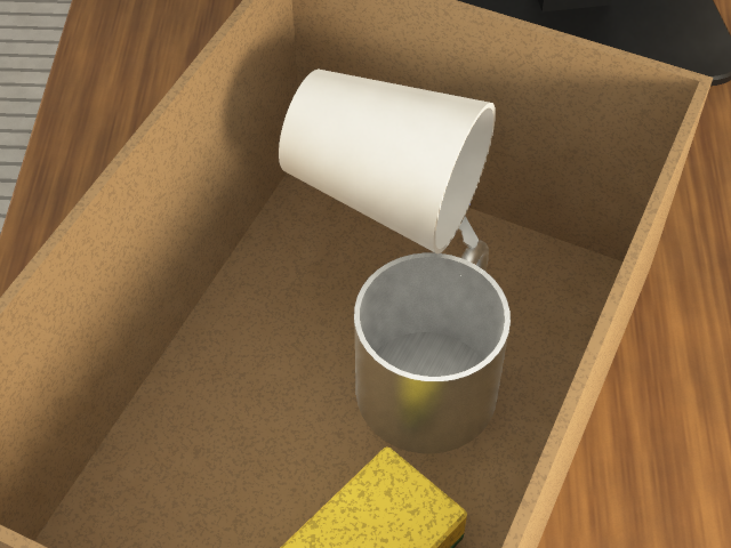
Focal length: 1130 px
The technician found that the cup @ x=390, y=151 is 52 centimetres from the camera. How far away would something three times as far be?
That comes to 156 centimetres.
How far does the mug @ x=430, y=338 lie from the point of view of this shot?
61 centimetres from the camera.
